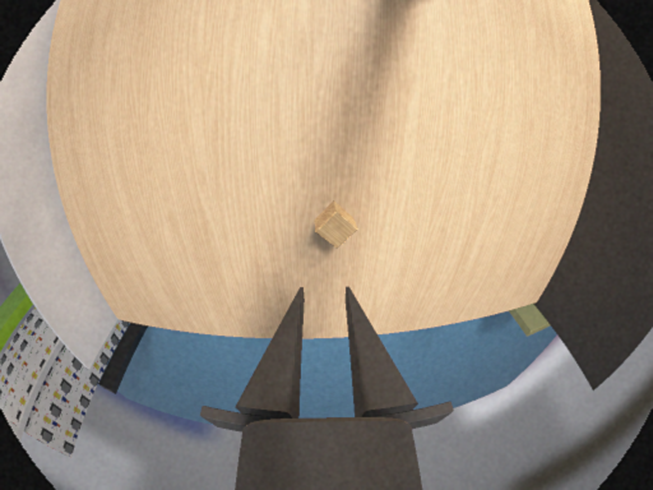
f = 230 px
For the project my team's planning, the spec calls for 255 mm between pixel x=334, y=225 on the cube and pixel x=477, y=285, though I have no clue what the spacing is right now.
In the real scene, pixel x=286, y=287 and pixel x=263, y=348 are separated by 1476 mm, point to point.
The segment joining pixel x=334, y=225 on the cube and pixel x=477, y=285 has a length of 306 mm.
